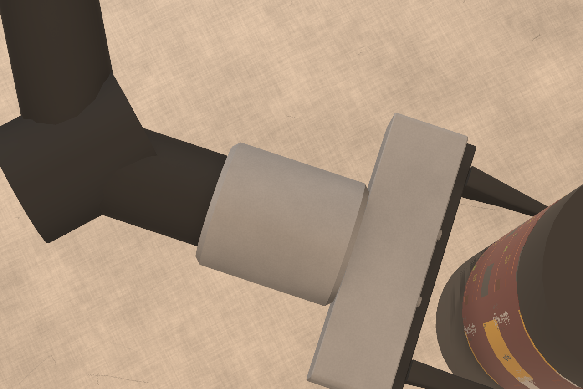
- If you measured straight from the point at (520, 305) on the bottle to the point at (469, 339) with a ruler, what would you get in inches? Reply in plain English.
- Around 4.4 inches.
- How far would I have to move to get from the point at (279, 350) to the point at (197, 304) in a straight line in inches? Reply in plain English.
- They're about 2.7 inches apart.
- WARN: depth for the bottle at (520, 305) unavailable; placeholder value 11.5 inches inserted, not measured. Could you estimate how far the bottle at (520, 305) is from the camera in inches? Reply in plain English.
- I'd say 19.6 inches.
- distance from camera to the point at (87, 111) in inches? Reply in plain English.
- The depth is 23.3 inches.
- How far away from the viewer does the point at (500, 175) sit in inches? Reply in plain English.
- That's 36.6 inches.
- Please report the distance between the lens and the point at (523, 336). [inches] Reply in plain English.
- It's roughly 20 inches from the lens.
